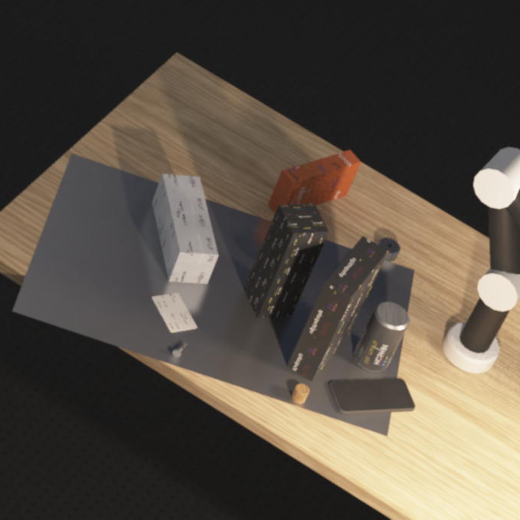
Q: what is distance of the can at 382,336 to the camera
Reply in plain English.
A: It's 11.7 ft away.
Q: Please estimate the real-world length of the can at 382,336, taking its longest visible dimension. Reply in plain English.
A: About 0.4 ft.
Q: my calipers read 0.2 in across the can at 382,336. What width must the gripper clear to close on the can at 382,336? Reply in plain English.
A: It looks closer to 0.2 ft, so I'd double-check that 0.2 in.
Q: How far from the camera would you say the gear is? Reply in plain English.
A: It's roughly 12.6 ft from the lens.
